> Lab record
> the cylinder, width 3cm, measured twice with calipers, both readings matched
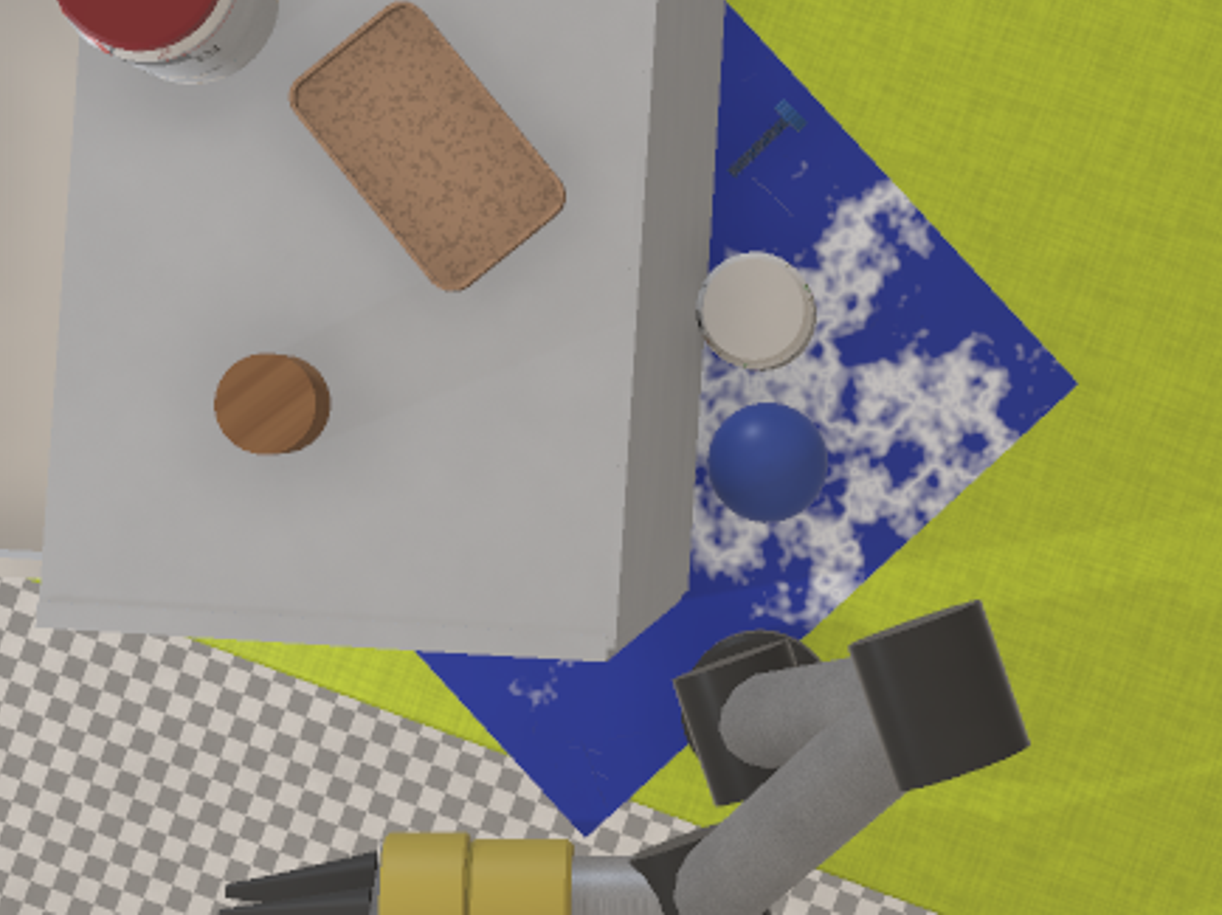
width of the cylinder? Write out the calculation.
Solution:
True size ≈ 3.0 cm (as stated)
There's nothing to calculate: the width is 3.0 cm.
